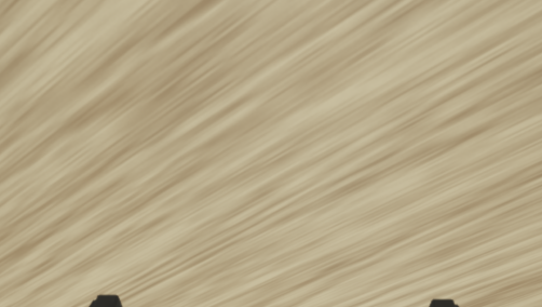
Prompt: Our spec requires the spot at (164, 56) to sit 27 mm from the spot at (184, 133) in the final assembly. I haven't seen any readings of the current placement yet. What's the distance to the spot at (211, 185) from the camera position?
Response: Around 125 mm

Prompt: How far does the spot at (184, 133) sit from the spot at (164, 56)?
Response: Around 22 mm

